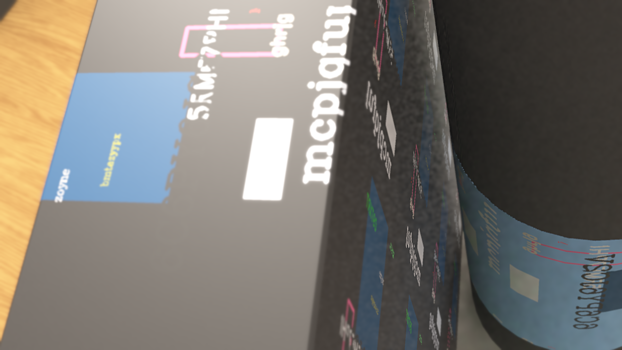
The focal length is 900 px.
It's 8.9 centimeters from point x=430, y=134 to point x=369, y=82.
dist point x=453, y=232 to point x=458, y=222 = 2.3 centimeters
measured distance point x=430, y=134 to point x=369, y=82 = 8.9 centimeters
